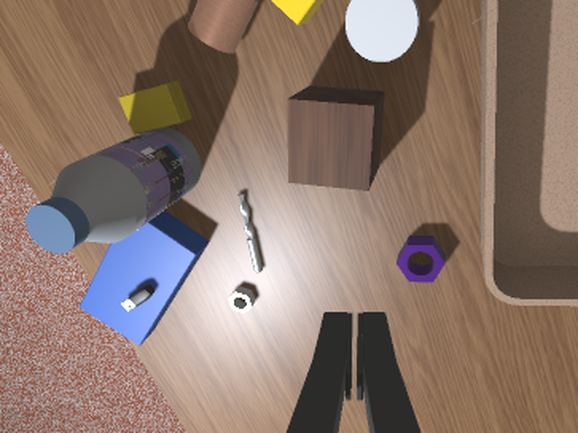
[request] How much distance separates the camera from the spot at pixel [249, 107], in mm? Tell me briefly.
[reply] The depth is 382mm.
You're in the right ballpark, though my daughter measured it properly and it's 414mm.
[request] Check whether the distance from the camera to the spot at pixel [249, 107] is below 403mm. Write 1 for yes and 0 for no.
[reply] 0
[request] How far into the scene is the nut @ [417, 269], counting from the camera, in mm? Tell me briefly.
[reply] 415mm from the camera.
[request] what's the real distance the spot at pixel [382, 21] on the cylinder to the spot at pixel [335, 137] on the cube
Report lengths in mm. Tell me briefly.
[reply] I get 80mm.
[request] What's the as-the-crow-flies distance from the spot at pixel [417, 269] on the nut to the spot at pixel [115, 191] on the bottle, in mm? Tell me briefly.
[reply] It comes to 240mm.
